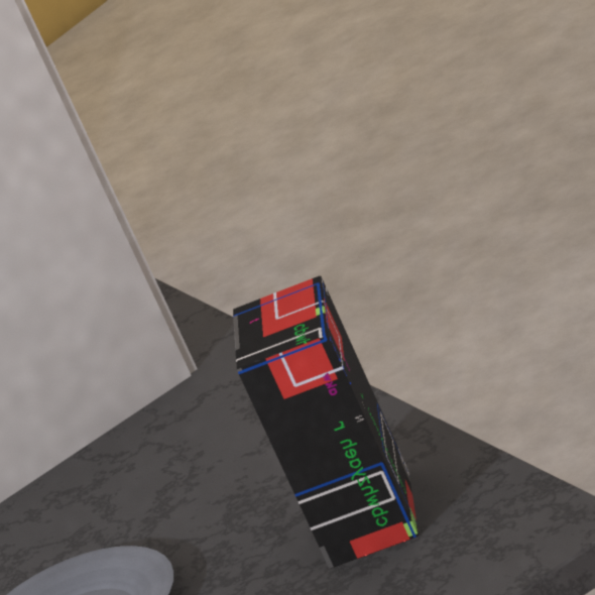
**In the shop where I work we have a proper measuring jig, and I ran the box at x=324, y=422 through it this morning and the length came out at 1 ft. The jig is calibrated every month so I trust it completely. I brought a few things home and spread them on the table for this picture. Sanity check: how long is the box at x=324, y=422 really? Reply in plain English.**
The span of the box at x=324, y=422 along its longest direction is 1 ft.

